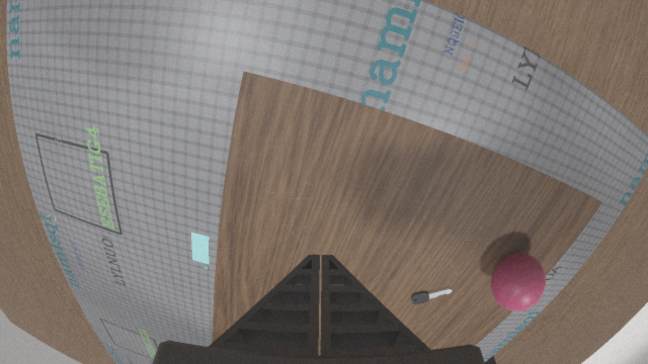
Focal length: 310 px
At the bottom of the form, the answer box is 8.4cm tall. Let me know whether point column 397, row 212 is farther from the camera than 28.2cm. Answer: no
